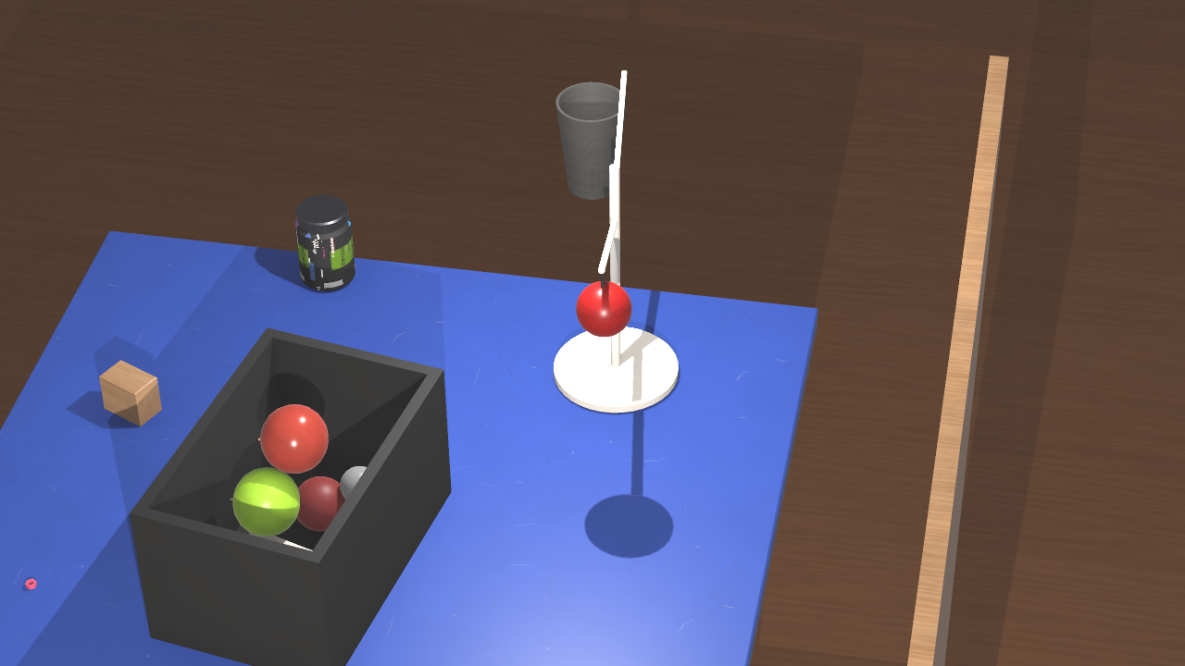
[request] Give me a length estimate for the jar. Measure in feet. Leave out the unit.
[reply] 0.4
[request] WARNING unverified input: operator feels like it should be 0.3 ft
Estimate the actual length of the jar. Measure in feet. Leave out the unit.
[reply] 0.4
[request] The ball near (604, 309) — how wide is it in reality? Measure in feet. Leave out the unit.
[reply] 0.2
